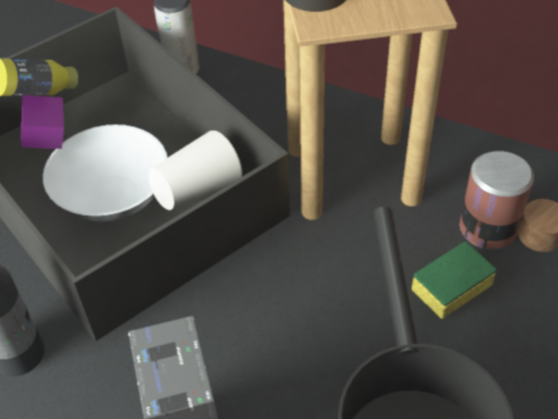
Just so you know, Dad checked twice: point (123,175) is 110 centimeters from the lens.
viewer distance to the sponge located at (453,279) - 94.3 centimeters.
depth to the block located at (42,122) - 104.1 centimeters.
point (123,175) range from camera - 110 centimeters.
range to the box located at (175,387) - 71.7 centimeters.
